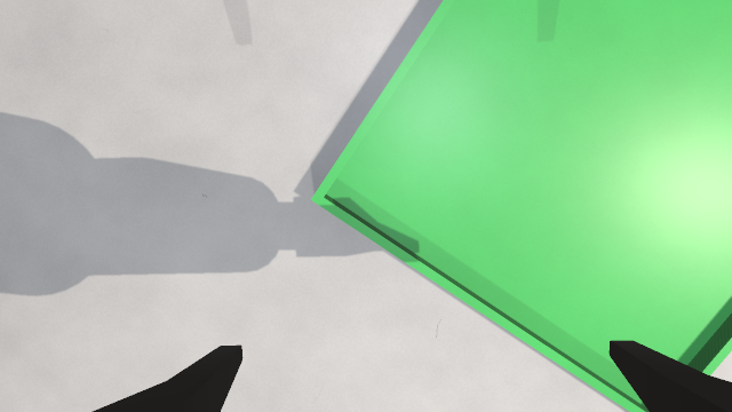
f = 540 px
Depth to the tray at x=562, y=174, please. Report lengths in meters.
around 0.222 metres
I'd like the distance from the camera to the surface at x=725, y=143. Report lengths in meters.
around 0.218 metres
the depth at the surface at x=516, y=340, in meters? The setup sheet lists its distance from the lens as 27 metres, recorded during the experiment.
It looks closer to 0.238 metres, so I'd double-check that 27 metres.
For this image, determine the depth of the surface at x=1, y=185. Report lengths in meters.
around 0.232 metres
